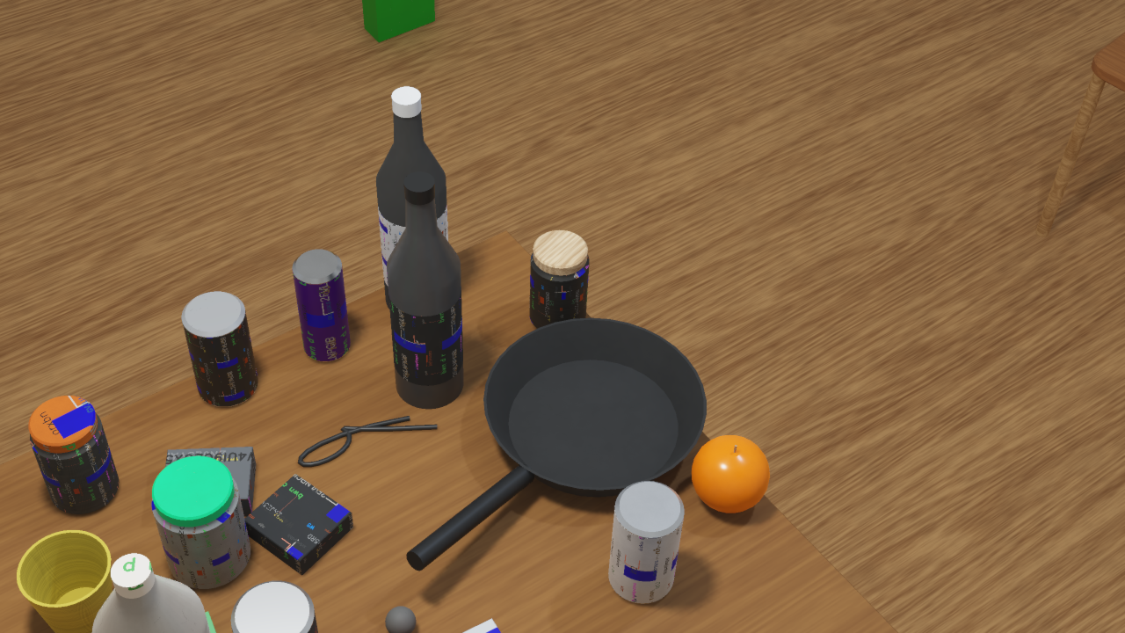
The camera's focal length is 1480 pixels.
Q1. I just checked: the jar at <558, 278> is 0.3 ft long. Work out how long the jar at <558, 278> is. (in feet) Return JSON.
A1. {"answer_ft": 0.3}

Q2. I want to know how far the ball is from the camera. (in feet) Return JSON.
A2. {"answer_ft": 4.1}

